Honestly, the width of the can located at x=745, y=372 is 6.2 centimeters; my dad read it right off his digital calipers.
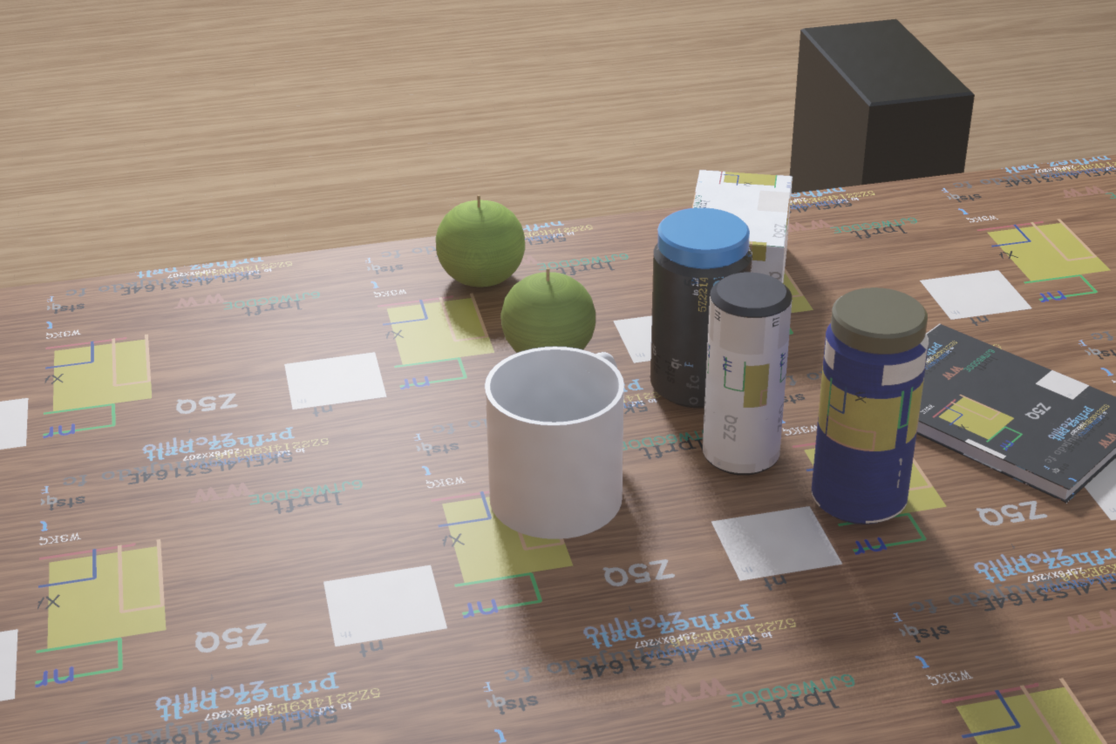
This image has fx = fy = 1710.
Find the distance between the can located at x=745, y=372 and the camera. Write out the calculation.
Real span ≈ 6.2 cm, as given
Endpoints: (706, 371), (785, 376)
Apparent span = √((785 − 706)² + (376 − 371)²) = 79 px
Distance from the camera = focal length × real span ÷ apparent span = 1710 × 6.2 ÷ 79 = 134.2 cm
